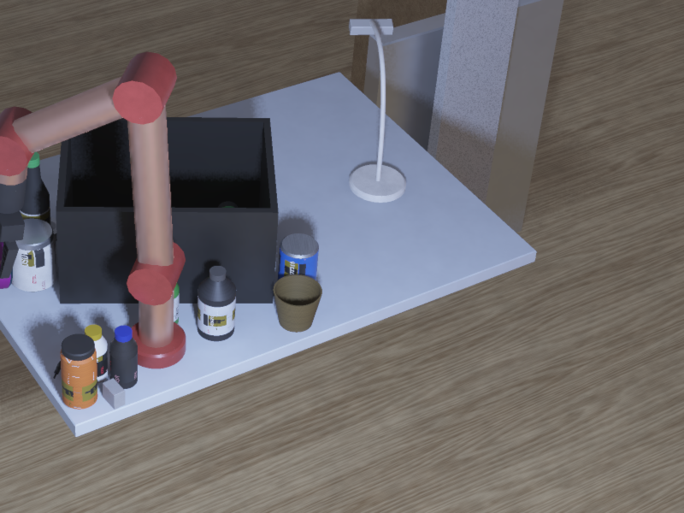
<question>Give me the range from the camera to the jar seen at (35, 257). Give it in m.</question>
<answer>3.04 m or so.</answer>
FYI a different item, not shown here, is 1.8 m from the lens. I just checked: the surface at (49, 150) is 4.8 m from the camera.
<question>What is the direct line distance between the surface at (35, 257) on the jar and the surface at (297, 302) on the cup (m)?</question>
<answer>0.49 m</answer>
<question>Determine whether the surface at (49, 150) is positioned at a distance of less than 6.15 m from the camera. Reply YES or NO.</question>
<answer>YES</answer>
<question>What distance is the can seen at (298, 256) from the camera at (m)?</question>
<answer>3.04 m.</answer>
